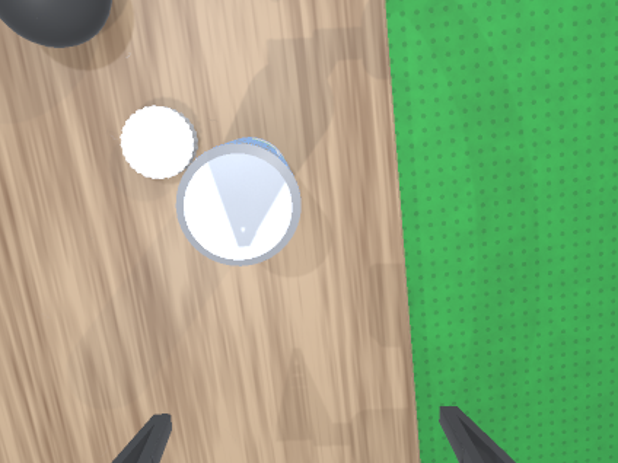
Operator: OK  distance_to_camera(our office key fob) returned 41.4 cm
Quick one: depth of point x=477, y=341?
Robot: 112.8 cm
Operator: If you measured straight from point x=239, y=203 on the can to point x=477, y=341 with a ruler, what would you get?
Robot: 107.4 cm
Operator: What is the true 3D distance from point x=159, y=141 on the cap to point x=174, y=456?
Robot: 24.8 cm
